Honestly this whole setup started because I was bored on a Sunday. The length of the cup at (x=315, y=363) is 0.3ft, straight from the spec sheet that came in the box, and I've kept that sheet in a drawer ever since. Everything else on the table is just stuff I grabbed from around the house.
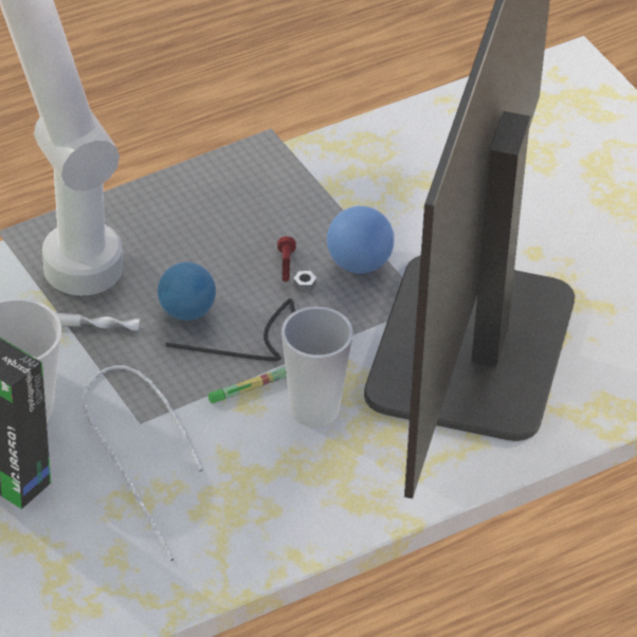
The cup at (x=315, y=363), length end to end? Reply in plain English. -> It's 0.3ft long.
